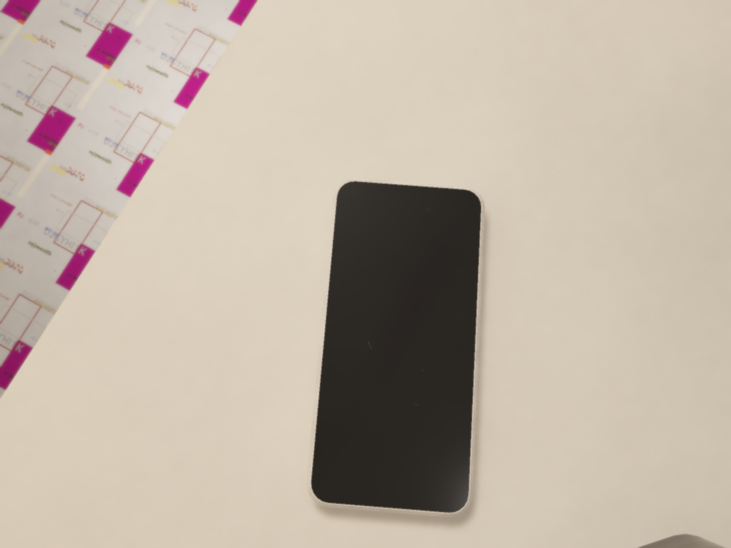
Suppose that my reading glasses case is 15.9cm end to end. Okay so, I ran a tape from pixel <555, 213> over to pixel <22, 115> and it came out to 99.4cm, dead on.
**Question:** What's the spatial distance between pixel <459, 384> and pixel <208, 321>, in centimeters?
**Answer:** approximately 11.5cm

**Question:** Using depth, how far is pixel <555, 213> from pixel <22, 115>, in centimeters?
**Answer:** 99.4cm

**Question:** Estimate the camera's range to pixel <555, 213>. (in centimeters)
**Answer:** approximately 29.3cm

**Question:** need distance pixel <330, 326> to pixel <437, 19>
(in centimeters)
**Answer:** approximately 16.3cm

